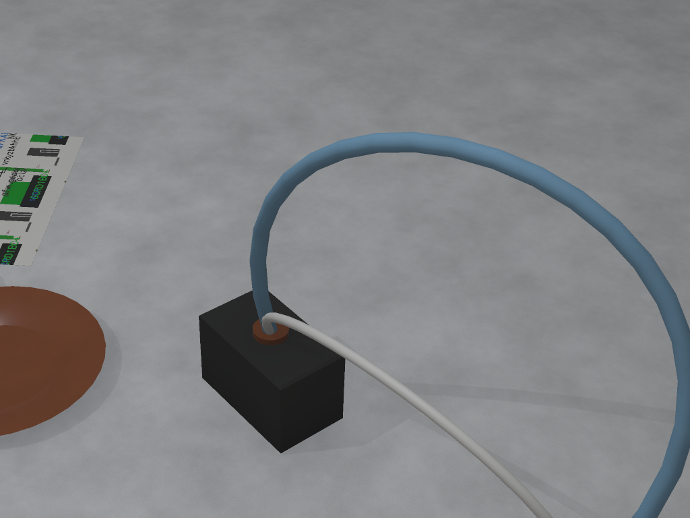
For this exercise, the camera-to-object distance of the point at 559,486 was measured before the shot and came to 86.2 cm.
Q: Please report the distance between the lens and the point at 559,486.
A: 86.2 cm.
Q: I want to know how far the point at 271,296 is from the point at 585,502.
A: ~27.5 cm.
